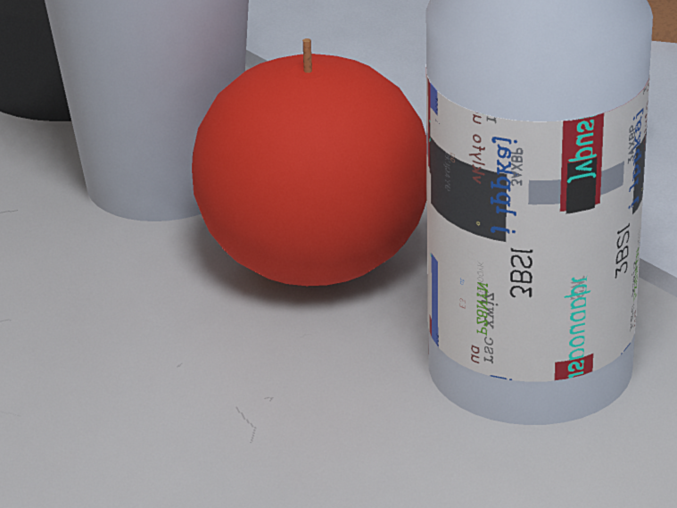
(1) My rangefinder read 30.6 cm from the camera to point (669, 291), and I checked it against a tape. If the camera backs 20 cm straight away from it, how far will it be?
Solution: 50.6 cm
